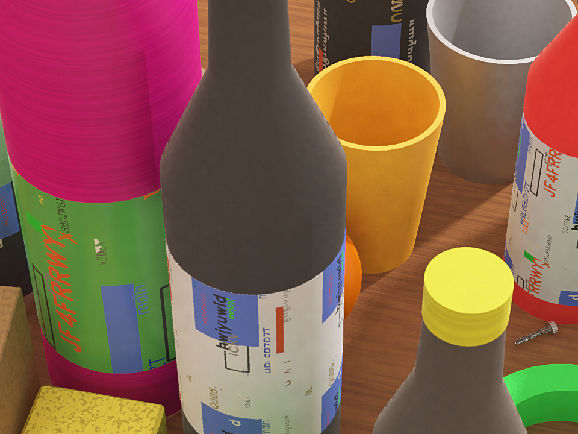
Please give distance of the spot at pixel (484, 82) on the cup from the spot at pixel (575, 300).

roughly 4.8 in

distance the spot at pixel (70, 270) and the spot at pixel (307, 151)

roughly 5.9 in

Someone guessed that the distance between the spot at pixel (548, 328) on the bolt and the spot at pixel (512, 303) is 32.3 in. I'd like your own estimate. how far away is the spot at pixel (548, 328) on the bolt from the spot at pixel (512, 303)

roughly 1.1 in

